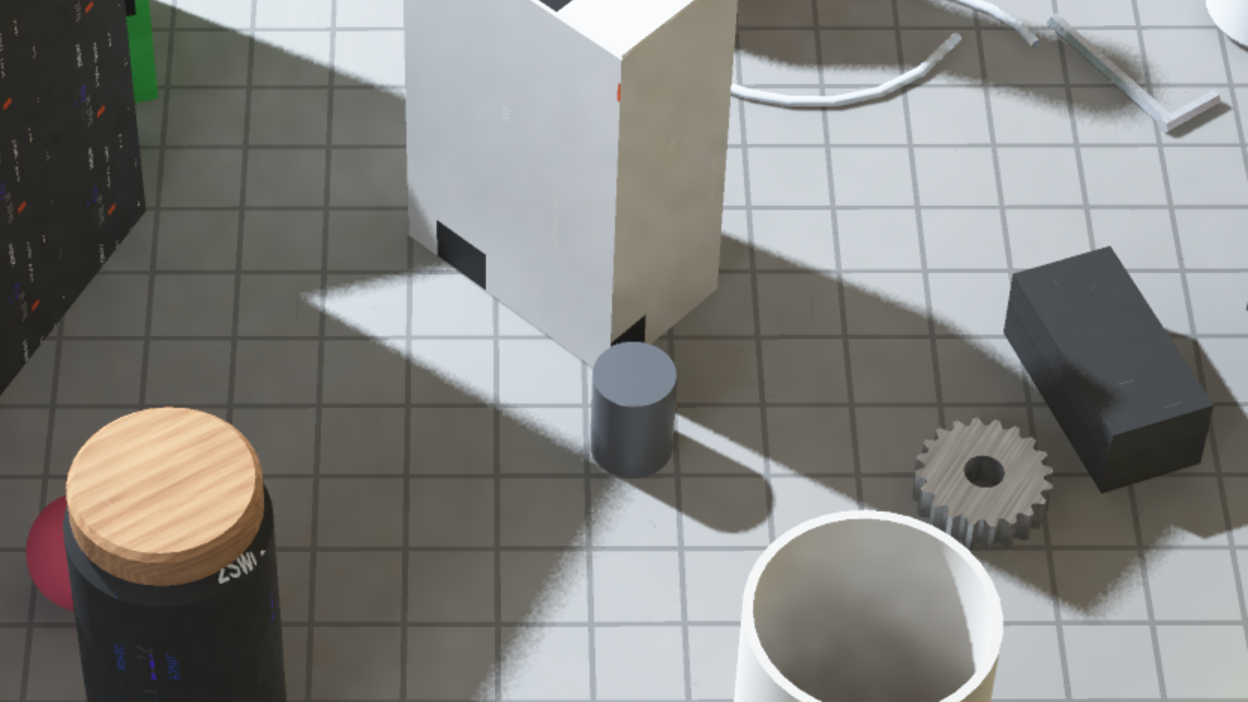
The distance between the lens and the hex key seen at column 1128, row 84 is 135.9 cm.
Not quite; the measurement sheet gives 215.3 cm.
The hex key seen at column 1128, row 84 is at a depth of 215.3 cm.
